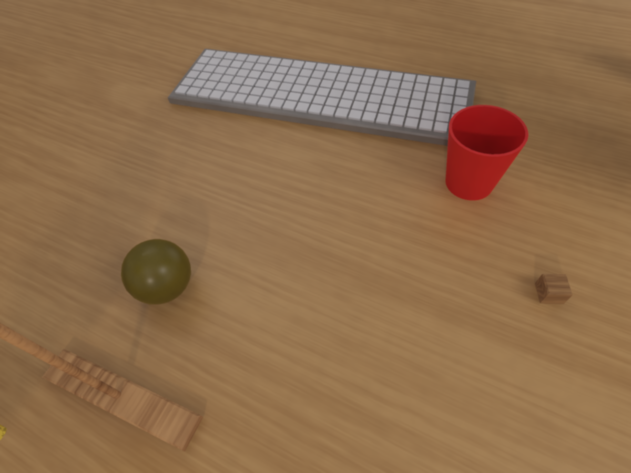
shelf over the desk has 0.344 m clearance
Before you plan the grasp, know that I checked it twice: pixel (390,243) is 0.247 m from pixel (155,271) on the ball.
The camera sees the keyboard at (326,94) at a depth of 0.595 m.
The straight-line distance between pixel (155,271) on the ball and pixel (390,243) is 0.247 m.
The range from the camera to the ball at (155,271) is 0.394 m.
